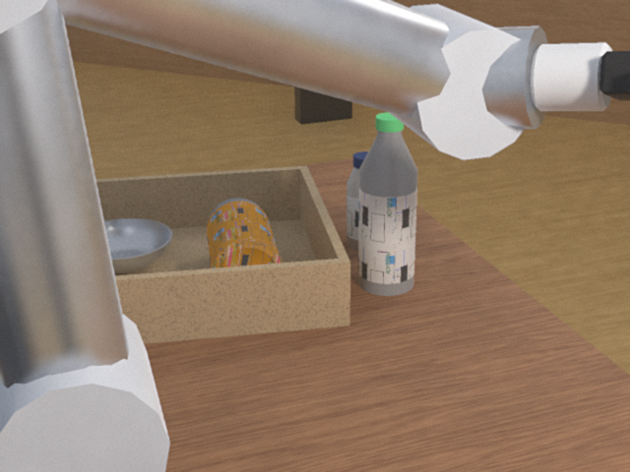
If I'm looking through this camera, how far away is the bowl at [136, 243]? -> 45.6in.
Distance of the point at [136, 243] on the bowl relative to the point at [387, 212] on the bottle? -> 13.4in.
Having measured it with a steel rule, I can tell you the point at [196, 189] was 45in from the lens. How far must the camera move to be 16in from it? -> 29in.
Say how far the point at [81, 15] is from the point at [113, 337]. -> 6.8in.
